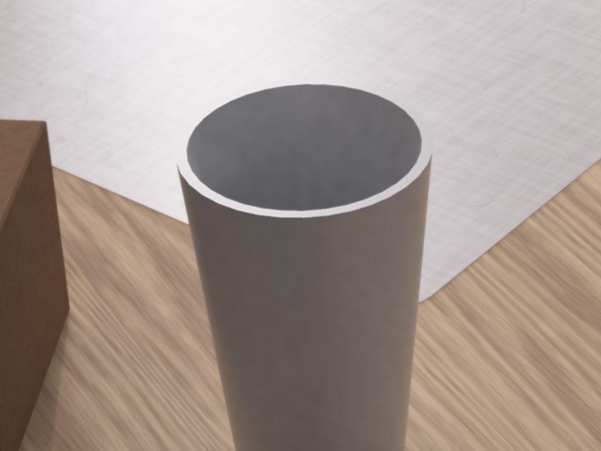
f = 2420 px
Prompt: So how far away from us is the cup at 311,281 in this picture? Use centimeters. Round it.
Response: 62 cm

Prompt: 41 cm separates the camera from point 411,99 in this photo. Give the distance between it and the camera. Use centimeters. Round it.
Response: 41 cm

